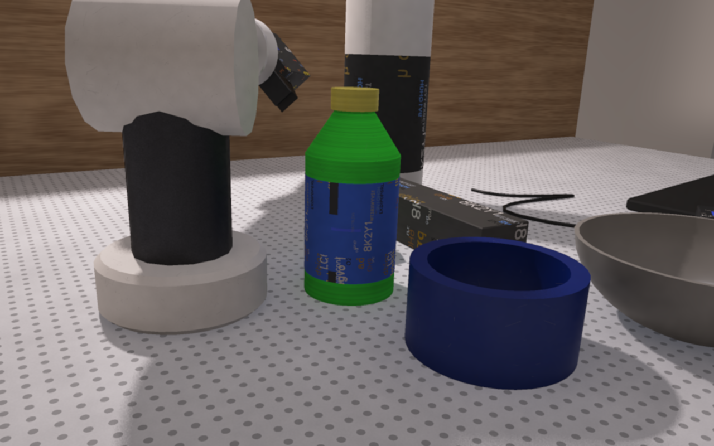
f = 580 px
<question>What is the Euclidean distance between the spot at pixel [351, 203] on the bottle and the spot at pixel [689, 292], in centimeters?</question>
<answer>Roughly 18.6 centimeters.</answer>
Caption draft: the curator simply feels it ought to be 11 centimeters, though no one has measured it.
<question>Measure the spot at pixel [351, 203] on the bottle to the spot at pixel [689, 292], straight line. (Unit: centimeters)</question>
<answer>Somewhere around 18.6 centimeters.</answer>
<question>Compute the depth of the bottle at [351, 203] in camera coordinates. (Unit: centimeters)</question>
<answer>35 centimeters.</answer>
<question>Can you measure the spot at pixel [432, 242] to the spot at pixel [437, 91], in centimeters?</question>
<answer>Close to 72.1 centimeters.</answer>
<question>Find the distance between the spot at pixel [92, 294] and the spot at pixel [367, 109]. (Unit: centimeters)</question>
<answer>Roughly 21.2 centimeters in a straight line.</answer>
